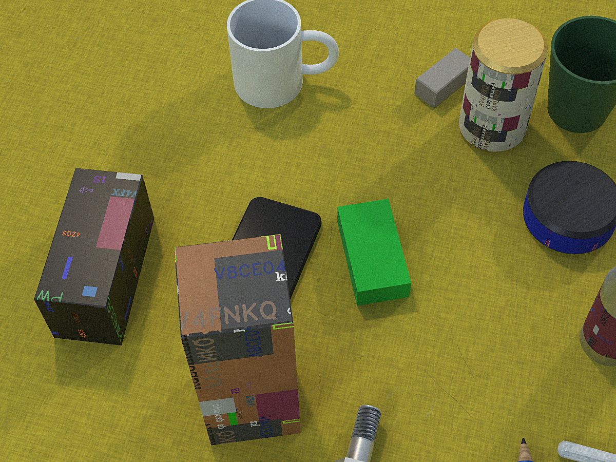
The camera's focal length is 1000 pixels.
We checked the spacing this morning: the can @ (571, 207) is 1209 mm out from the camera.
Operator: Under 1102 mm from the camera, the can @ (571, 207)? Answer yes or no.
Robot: No.
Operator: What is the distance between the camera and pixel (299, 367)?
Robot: 1154 mm.
